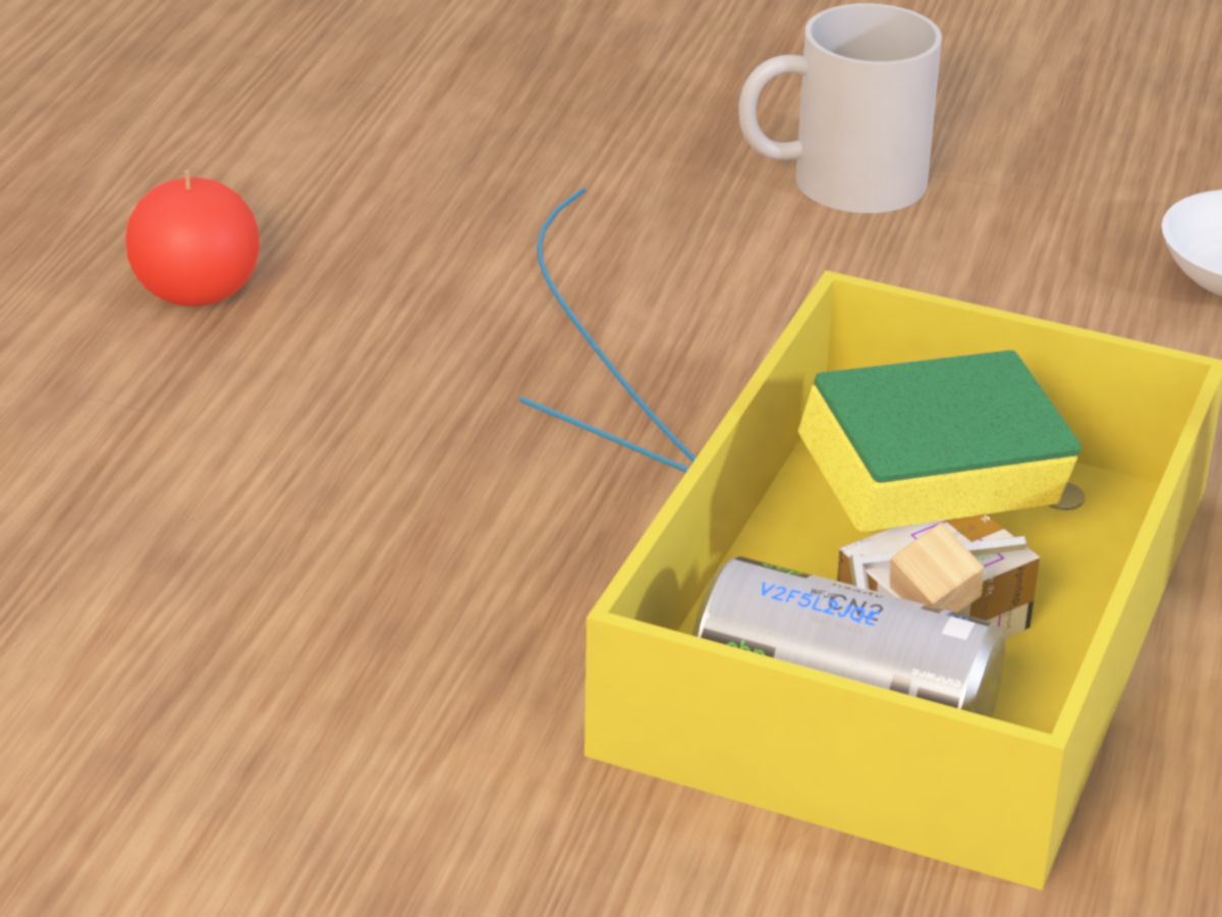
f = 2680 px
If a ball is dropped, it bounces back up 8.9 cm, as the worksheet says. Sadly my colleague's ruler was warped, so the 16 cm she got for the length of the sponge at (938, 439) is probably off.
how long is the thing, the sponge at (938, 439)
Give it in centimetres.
roughly 11.5 centimeters
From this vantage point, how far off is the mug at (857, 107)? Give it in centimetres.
roughly 148.1 centimeters
